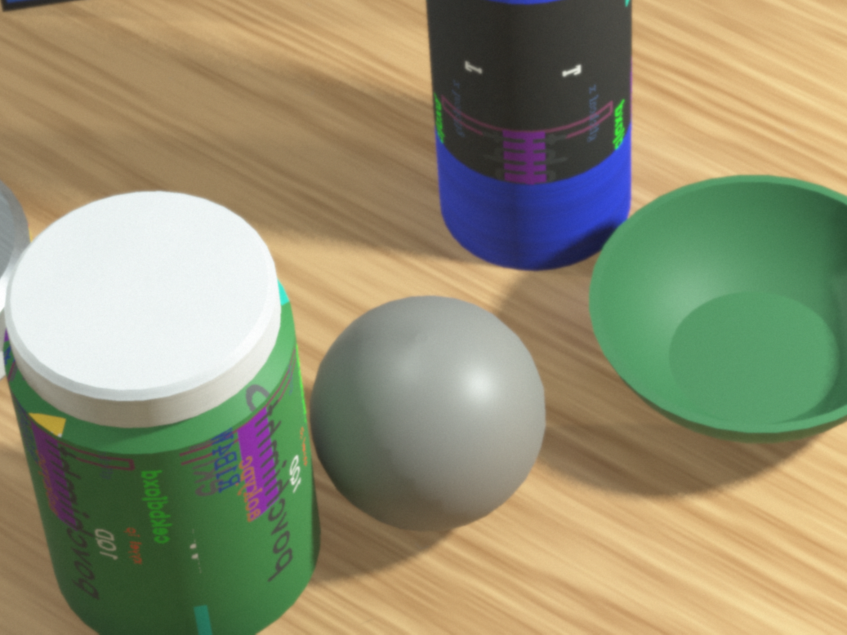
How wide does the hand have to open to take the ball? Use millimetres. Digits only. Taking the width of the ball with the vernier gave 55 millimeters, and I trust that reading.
55
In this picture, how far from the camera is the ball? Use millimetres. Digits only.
710
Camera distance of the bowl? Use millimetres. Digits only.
787
